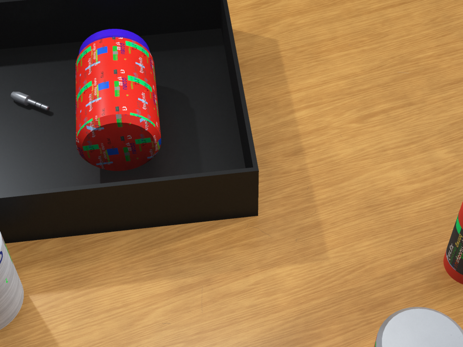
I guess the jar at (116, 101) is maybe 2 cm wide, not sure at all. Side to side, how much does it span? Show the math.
Depth ≈ 87.4 cm
Edge pixels: (75, 100), (157, 99)
Size in the image = sqrt((157 - 75)^2 + (100 - 99)^2) = 82 px
Focal length ≈ 820 px
Actual size = depth * size in the image / focal length = 87.4 * 82 / 820 = 8.7 cm
